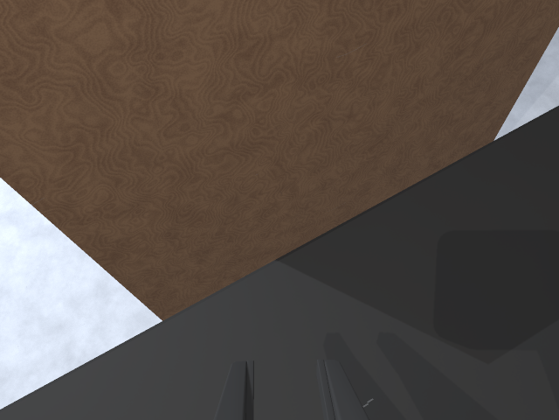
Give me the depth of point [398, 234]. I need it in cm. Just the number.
21.4

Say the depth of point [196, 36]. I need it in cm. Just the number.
40.4

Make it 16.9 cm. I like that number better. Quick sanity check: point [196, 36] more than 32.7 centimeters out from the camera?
Yes.

